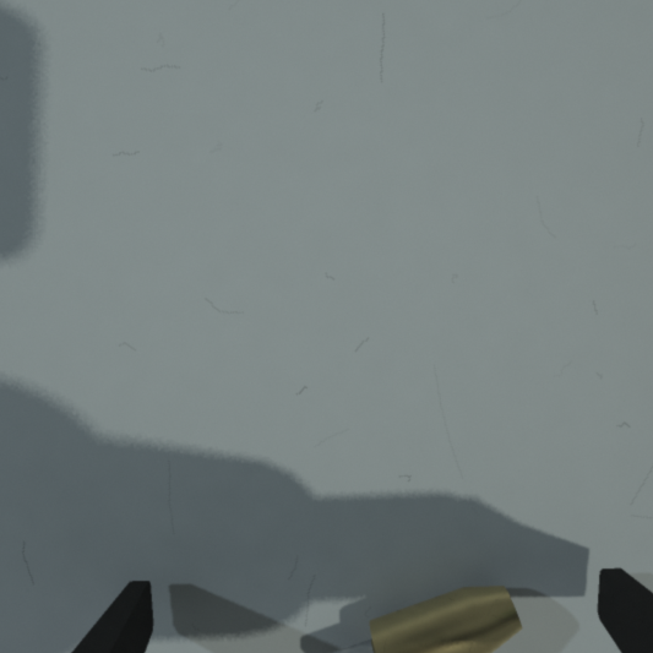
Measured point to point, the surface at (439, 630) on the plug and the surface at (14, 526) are 8 centimetres apart.
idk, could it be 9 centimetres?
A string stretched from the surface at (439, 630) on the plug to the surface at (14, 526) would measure 8 centimetres.
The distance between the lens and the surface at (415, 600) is 11 centimetres.
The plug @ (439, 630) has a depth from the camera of 10 centimetres.
